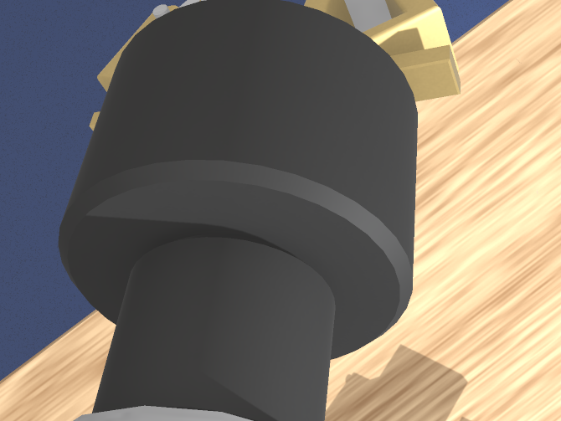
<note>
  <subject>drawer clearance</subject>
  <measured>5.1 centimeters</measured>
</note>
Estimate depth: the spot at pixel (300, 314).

17.3 centimeters

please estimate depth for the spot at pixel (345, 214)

17.1 centimeters

